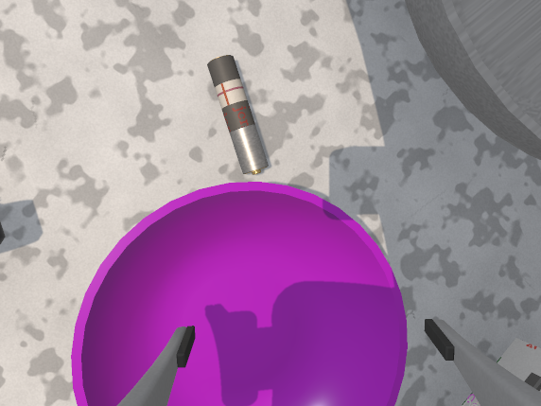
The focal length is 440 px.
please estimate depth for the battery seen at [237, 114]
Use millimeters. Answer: 163 millimeters
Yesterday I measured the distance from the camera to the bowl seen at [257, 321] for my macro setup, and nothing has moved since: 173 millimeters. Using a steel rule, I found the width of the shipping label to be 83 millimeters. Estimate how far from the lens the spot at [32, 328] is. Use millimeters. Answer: 159 millimeters
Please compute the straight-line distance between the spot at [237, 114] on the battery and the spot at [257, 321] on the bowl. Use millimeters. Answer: 80 millimeters
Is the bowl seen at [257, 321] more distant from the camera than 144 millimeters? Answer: Yes
